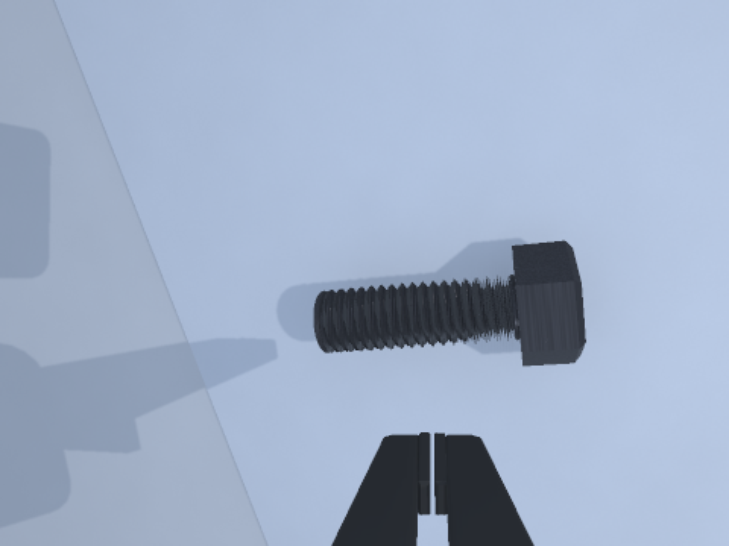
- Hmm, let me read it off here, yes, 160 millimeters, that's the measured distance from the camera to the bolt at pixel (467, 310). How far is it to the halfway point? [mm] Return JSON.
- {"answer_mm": 80}
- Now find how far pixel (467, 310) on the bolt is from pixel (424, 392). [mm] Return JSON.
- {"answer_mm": 45}
